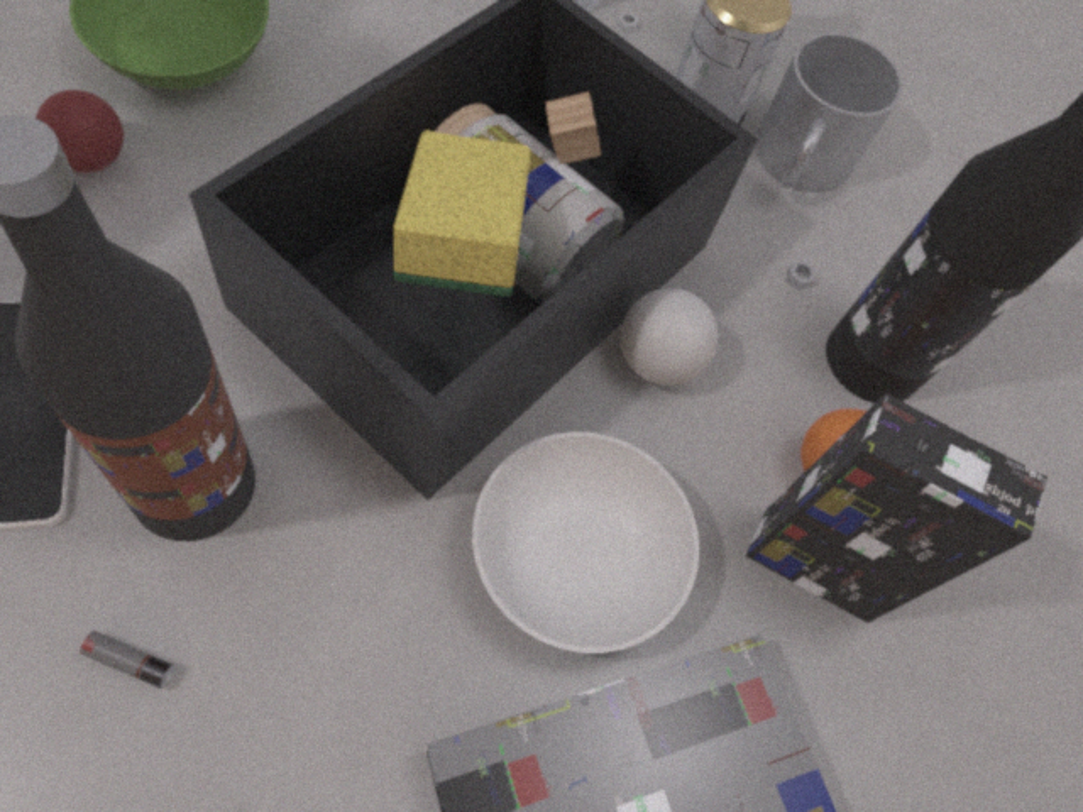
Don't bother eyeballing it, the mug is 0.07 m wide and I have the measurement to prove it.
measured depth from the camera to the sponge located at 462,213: 0.43 m
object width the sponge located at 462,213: 0.06 m
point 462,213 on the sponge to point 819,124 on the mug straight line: 0.27 m
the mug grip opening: 0.07 m
